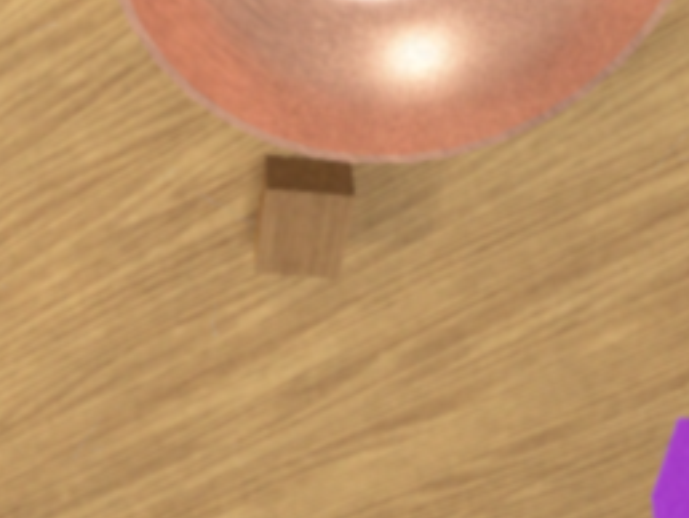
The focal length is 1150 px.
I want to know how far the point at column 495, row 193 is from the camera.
0.41 metres

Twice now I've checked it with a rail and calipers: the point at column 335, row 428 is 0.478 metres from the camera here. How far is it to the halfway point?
0.239 metres

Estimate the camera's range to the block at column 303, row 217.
0.385 metres

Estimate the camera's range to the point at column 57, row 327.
0.436 metres

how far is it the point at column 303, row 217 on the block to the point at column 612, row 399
0.164 metres

